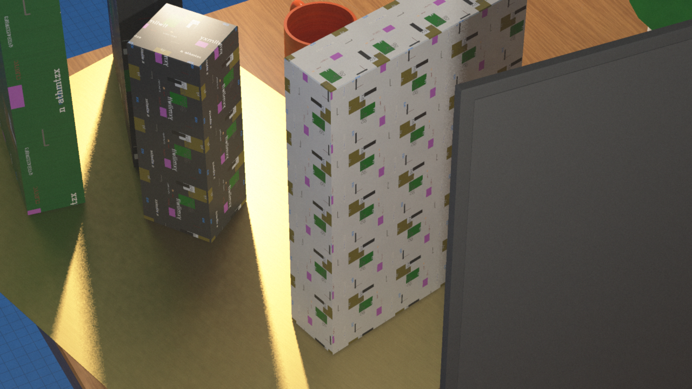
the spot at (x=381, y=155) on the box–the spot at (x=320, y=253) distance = 102 mm
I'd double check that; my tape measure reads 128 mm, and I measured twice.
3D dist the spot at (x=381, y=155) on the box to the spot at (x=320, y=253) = 128 mm
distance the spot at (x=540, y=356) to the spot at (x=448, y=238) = 191 mm
